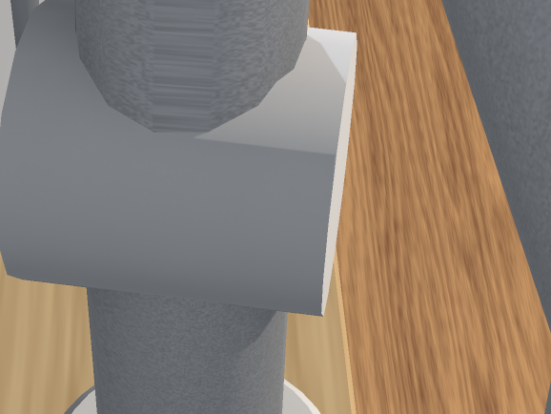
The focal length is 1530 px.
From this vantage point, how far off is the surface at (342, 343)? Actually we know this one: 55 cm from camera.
55 cm
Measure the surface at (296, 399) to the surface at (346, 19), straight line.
Roughly 125.6 cm
